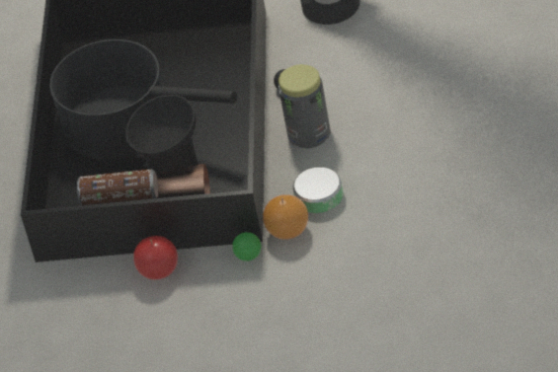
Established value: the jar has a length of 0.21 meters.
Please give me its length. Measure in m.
0.21 meters.
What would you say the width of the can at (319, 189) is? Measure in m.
0.12 meters.
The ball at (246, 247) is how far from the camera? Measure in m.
5.39 meters.
